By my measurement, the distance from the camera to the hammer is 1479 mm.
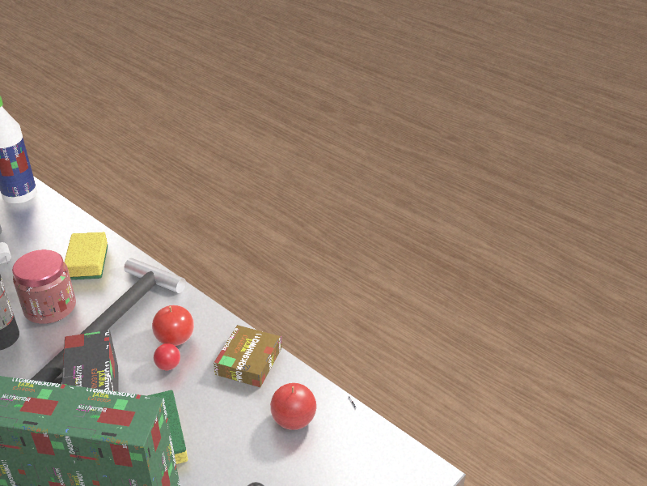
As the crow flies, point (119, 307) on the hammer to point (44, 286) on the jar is 141 mm.
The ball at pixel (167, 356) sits 1363 mm from the camera.
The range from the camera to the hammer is 1479 mm.
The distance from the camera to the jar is 1427 mm.
